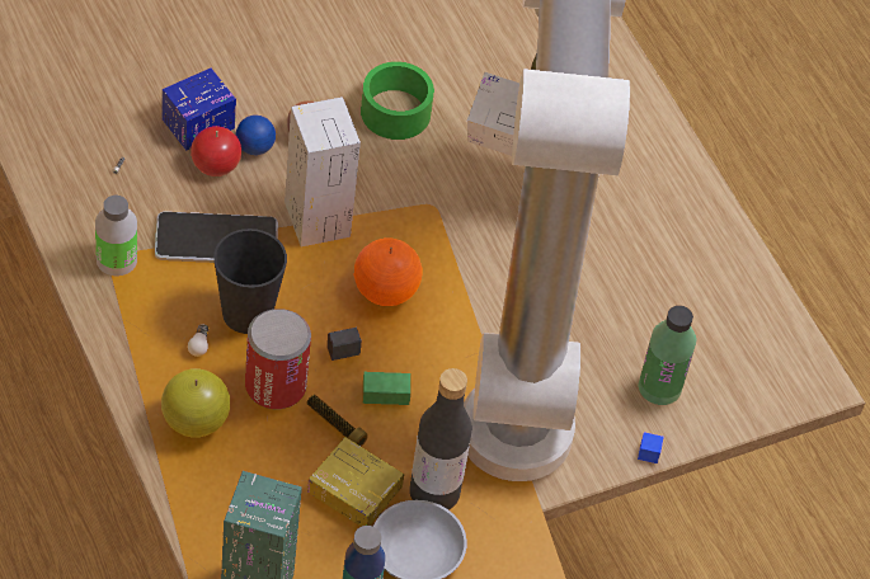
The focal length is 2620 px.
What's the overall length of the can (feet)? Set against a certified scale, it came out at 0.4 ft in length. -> 0.4 ft
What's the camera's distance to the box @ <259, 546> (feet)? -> roughly 9.1 ft
